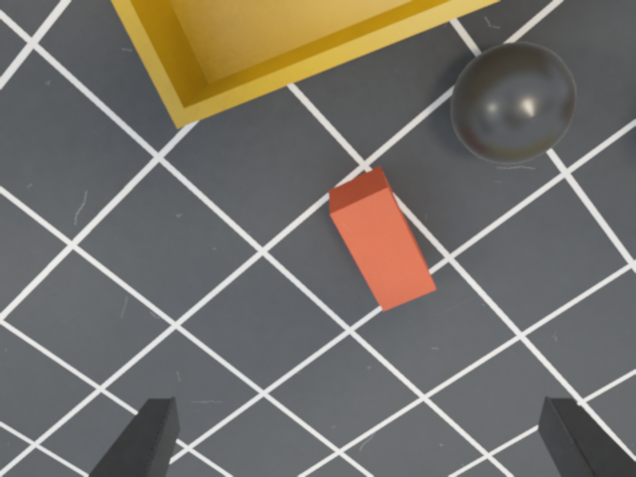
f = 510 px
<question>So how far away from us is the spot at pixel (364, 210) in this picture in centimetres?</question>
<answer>About 18.7 cm.</answer>
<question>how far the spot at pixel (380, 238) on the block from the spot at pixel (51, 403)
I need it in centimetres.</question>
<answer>About 19.2 cm.</answer>
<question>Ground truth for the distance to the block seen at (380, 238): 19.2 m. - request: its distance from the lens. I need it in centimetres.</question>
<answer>It looks closer to 19.2 cm, so I'd double-check that 19.2 m.</answer>
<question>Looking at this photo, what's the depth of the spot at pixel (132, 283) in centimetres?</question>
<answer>About 22.8 cm.</answer>
